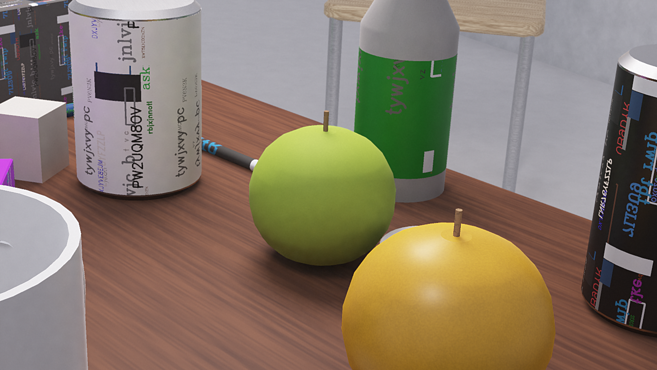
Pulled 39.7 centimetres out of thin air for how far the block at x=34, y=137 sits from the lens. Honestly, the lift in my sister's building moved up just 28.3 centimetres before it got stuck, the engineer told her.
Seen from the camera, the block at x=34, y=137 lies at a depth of 56.2 centimetres.
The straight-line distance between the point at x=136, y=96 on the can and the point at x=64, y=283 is 29.8 centimetres.
